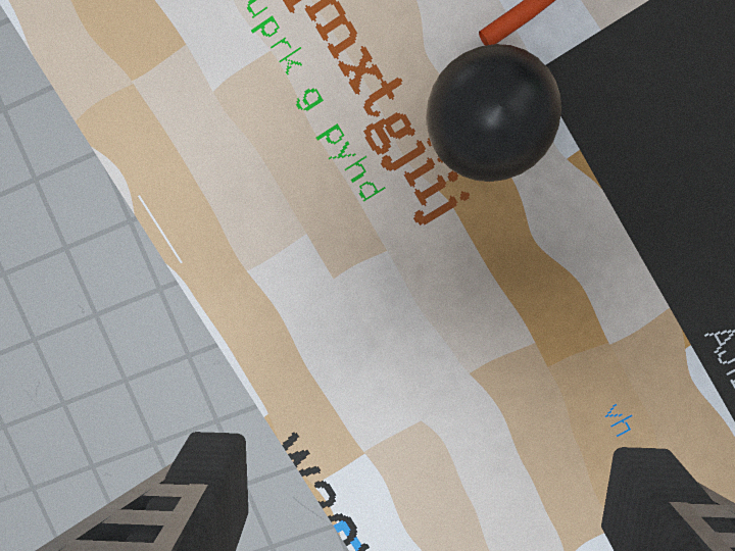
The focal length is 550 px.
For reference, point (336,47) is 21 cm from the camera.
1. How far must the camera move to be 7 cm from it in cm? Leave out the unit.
14
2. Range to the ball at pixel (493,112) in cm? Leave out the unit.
16.6
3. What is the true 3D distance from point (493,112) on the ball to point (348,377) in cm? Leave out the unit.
11.7
